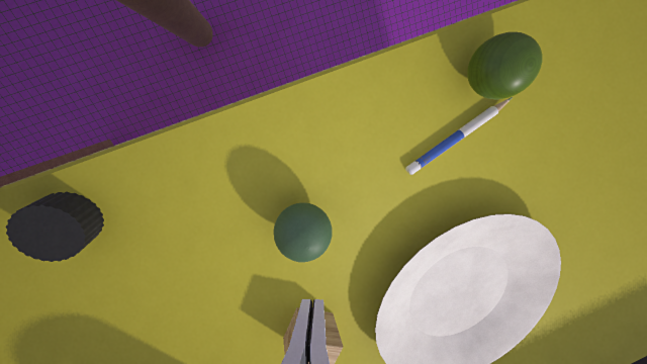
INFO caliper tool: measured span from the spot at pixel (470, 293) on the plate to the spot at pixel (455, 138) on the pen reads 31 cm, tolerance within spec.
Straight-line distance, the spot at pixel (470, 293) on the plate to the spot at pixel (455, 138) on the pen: 31 cm.
